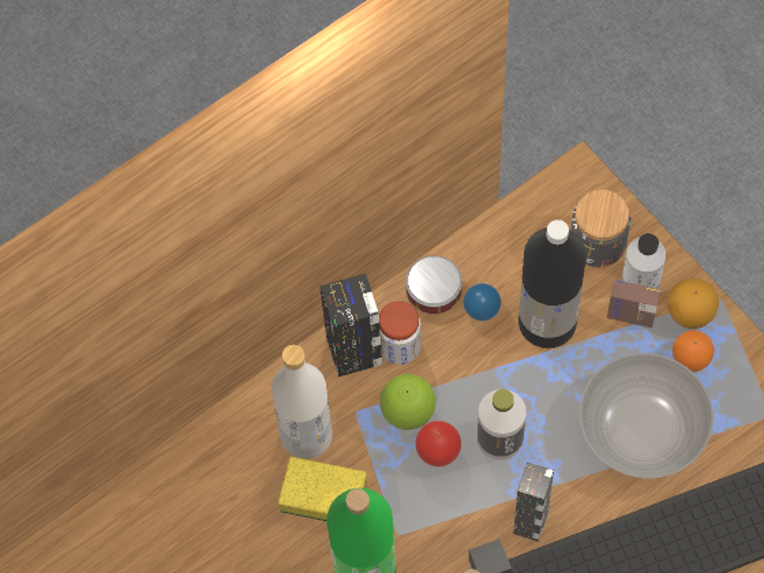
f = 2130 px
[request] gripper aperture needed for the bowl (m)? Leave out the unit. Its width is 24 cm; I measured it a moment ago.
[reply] 0.24
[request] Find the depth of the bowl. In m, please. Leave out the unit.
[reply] 3.95
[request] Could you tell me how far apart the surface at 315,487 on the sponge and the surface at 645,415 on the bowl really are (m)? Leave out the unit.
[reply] 0.63
